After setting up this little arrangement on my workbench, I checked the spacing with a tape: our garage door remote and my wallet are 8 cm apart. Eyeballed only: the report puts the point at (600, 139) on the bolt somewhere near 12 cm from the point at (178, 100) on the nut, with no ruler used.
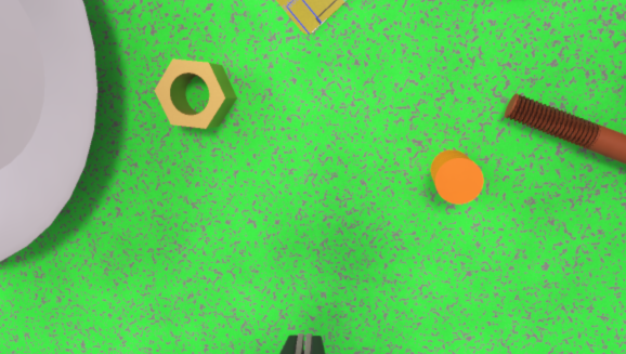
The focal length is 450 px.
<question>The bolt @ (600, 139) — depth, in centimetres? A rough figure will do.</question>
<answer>16 cm</answer>
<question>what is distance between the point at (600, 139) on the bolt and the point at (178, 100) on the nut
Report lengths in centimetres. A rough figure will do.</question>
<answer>16 cm</answer>
